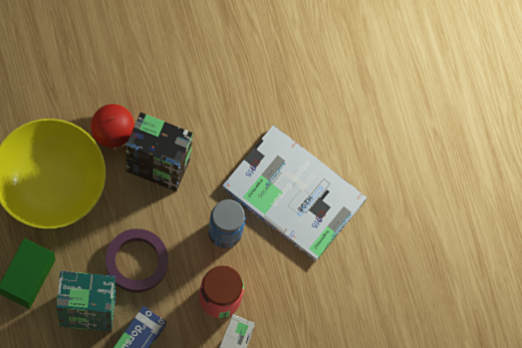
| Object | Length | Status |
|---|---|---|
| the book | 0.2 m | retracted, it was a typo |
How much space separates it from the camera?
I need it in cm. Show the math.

Physical size ≈ 21.0 cm
Edge pixels: (247, 156), (341, 229)
Apparent size = √((341 − 247)² + (229 − 156)²) = 119 px
Focal length ≈ 1940 px
Depth = focal length × physical size / apparent size = 1940 × 21.0 / 119 = 342.4 cm
